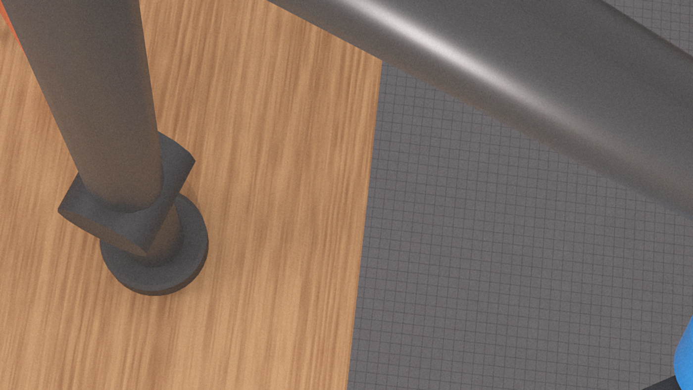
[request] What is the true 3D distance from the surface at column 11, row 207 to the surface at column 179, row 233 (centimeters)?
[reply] 17.9 cm.
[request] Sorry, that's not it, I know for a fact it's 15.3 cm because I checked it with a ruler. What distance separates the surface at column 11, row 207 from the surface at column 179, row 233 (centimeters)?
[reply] 15.3 cm.
